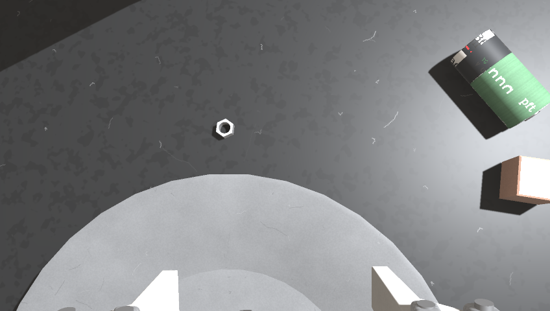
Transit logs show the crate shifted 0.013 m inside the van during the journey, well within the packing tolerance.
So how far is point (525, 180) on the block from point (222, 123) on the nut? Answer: approximately 0.166 m
